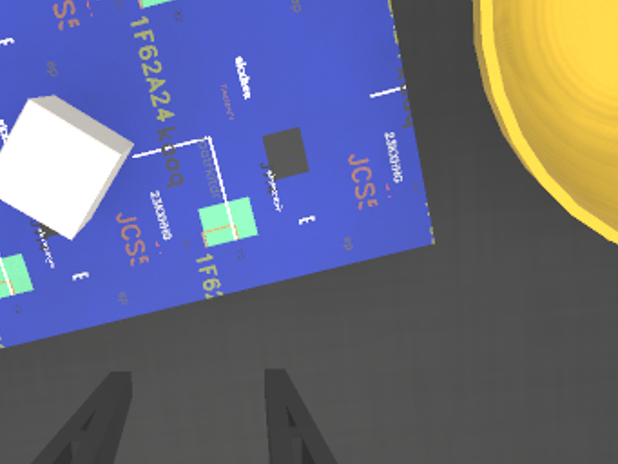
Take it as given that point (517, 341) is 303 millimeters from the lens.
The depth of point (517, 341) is 303 millimeters.
